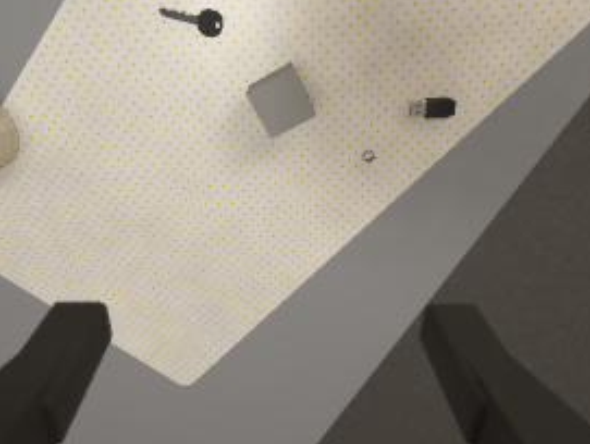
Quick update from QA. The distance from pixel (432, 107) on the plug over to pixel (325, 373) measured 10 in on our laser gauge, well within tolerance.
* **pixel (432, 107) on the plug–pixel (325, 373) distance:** 10 in
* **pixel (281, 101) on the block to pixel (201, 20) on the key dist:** 3 in
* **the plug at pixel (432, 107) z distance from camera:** 12 in
